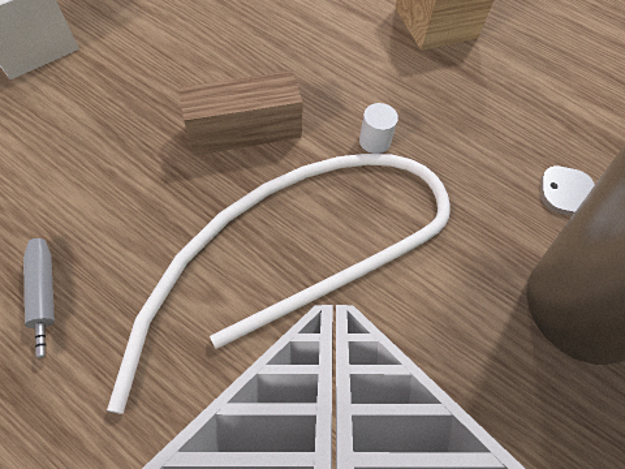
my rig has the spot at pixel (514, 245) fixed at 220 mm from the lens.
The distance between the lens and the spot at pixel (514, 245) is 220 mm.
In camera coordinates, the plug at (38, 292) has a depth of 191 mm.
